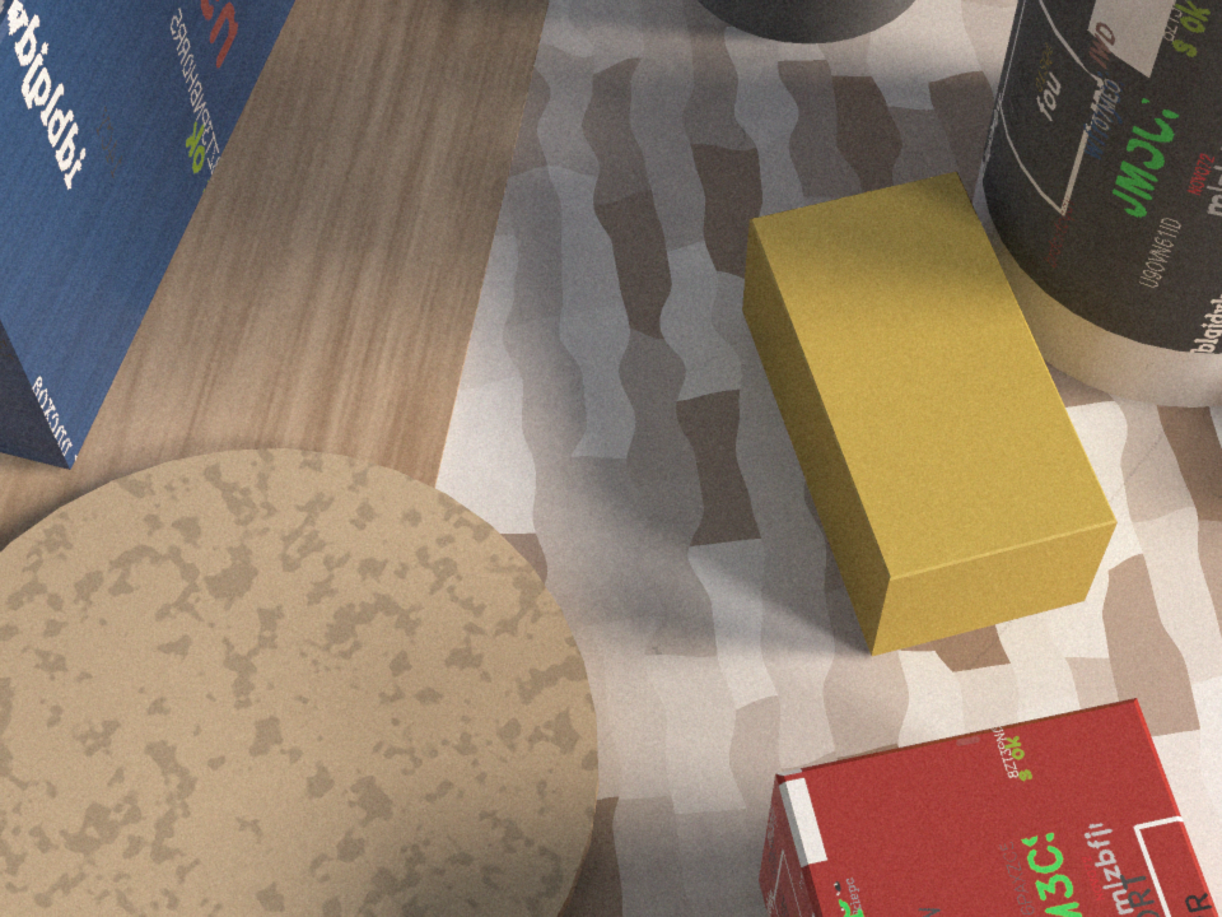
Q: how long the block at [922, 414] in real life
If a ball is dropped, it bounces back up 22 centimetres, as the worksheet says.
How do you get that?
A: Distance from the camera ≈ 30.1 cm
Edges: (847, 196), (1006, 621)
Size in the image = √((1006 - 847)² + (621 - 196)²) = 454 px
Focal length ≈ 2080 px
Physical size = distance from the camera · size in the image / focal length = 30.1 · 454 / 2080 = 6.6 cm
